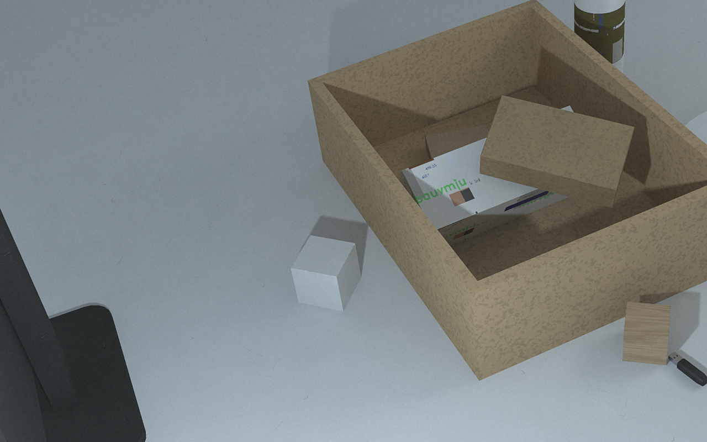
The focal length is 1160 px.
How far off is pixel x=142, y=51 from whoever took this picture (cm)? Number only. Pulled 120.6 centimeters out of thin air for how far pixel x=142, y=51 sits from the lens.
165.1
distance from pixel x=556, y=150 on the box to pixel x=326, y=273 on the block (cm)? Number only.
26.7
